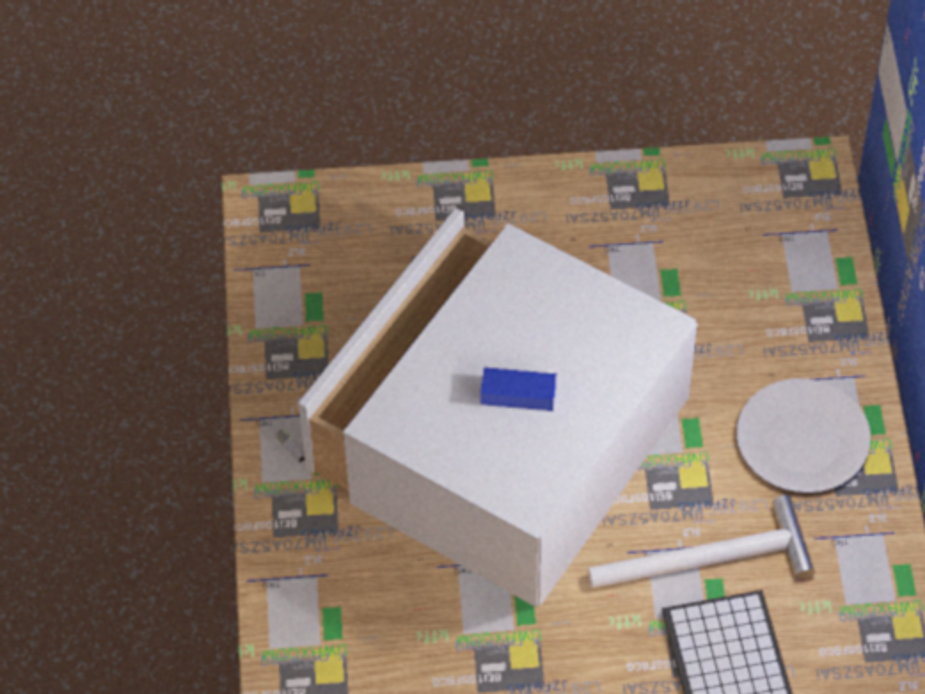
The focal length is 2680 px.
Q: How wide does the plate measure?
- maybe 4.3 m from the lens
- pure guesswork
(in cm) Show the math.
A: Depth: about 347.3 cm
Opposite edges: (737, 434), (869, 434)
Size in the image = 869 - 737 = 132 px
Physical size = depth * size in the image / focal length = 347.3 * 132 / 2680 = 17.1 cm
